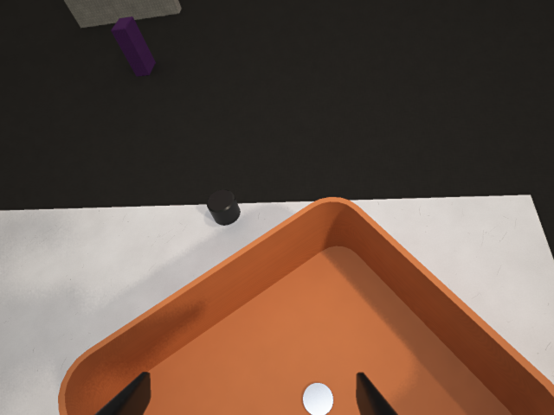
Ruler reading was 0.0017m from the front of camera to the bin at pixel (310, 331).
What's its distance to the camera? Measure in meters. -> Roughly 0.303m. The 0.0017m figure must have the wrong number or unit.
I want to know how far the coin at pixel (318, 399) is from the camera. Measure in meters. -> about 0.271m
